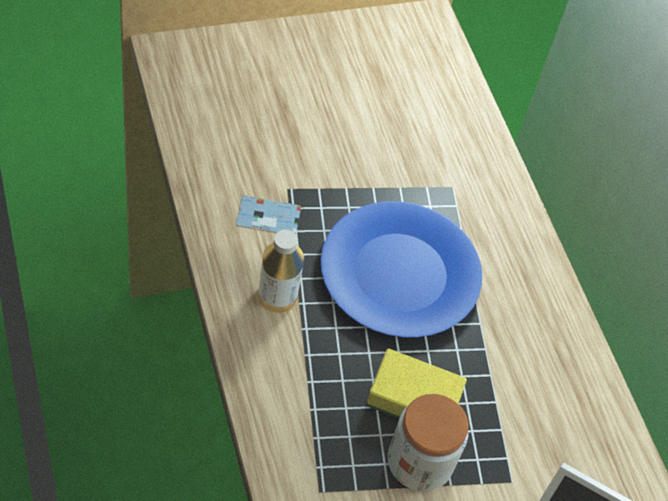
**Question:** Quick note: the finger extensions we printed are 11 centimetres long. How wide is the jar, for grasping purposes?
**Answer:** 8 centimetres

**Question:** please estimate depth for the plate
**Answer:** 172 centimetres

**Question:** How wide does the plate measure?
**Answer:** 23 centimetres

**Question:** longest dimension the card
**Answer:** 9 centimetres

